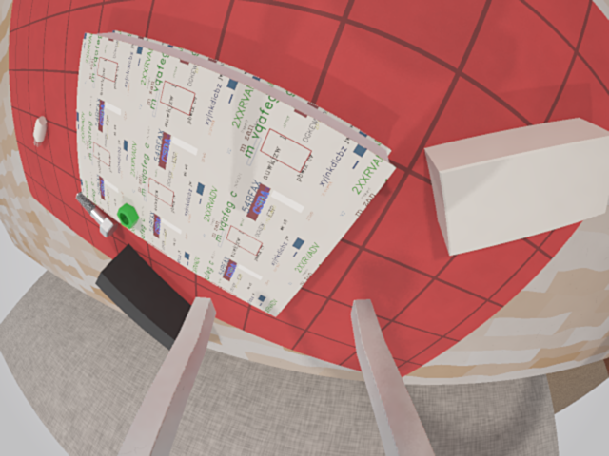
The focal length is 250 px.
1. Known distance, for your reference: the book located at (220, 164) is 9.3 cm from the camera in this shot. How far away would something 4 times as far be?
37.2 cm
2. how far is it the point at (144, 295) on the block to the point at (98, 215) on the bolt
Approximately 7.5 cm
